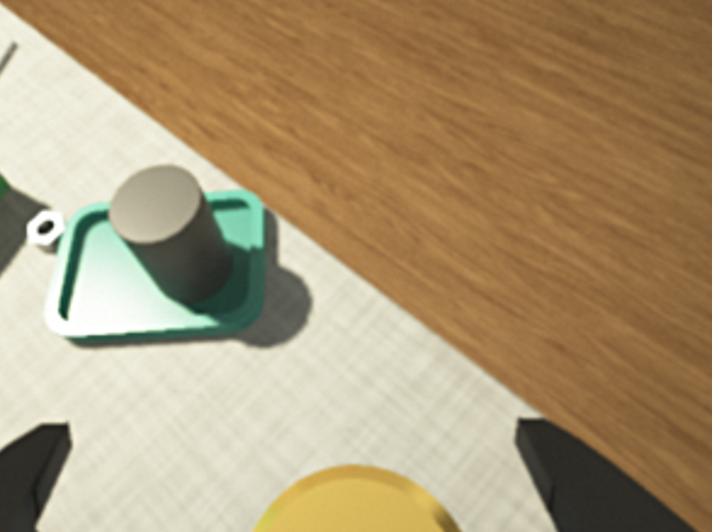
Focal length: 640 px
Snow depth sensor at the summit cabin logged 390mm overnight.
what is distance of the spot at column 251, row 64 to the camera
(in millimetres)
It's about 1413 millimeters away.
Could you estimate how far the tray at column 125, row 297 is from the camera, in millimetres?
Around 327 millimeters.
